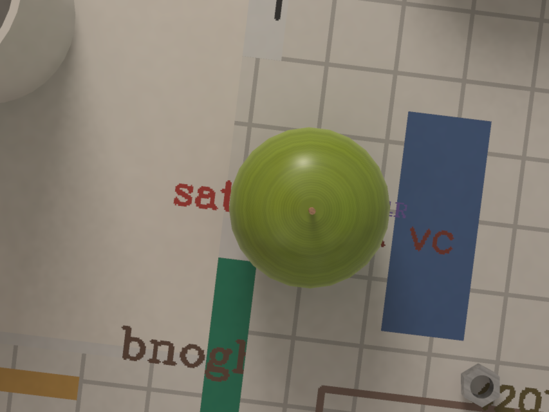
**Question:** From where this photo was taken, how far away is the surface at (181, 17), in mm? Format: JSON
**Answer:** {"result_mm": 469}

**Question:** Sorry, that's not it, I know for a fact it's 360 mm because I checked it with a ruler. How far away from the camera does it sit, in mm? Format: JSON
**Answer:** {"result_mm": 360}

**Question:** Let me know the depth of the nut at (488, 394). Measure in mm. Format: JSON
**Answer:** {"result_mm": 359}

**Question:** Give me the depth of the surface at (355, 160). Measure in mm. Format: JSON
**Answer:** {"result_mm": 322}

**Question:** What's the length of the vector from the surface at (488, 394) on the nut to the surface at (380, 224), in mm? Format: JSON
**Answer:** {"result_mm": 80}

